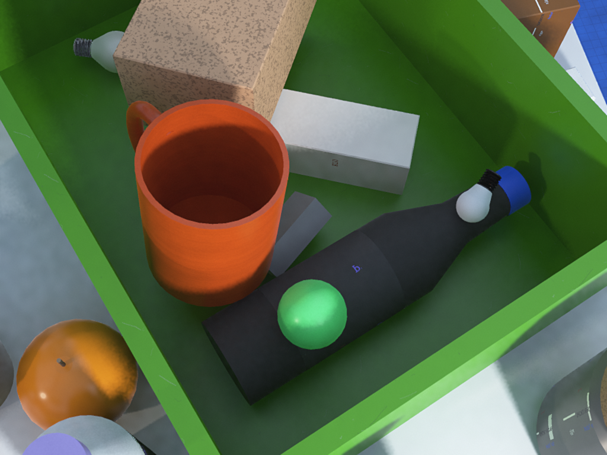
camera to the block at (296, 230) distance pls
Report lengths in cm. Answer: Roughly 51 centimetres.
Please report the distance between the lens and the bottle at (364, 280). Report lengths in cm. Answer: Roughly 47 centimetres.
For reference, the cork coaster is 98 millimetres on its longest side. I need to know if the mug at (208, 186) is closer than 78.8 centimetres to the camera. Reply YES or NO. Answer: YES.
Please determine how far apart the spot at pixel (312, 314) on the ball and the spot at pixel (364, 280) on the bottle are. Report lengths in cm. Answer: Roughly 6 centimetres.
